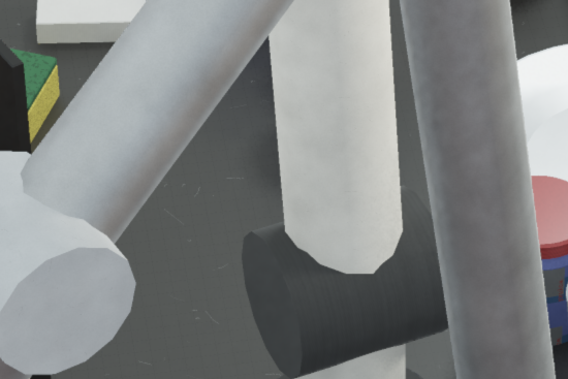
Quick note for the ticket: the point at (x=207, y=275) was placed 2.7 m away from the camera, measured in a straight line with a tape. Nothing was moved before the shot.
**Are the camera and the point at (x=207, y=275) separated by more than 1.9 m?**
yes

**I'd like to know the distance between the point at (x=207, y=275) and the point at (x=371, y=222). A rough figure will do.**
about 0.3 m

